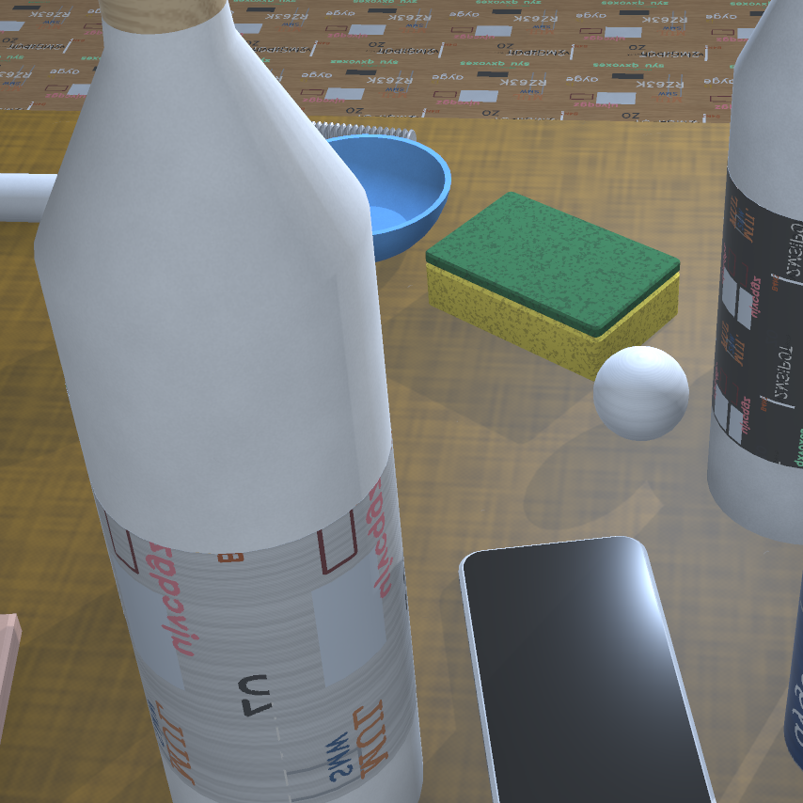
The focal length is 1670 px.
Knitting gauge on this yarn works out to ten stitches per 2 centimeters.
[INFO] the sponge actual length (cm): 10.8
